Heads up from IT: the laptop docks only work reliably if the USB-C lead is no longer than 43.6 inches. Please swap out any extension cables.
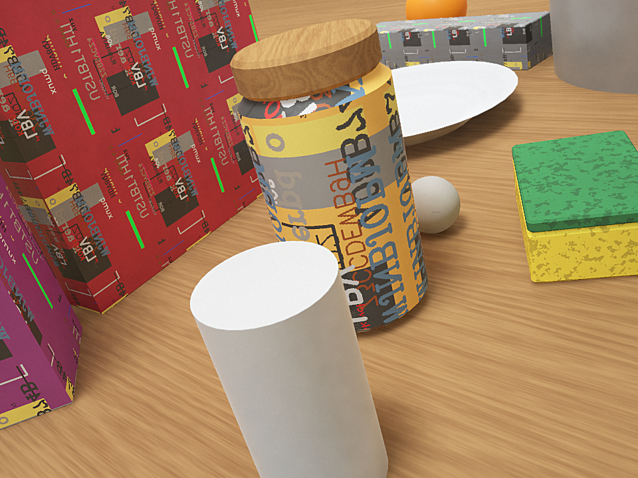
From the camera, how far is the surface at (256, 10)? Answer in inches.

That's 54.5 inches.

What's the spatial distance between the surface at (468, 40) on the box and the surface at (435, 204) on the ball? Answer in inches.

It comes to 12.5 inches.

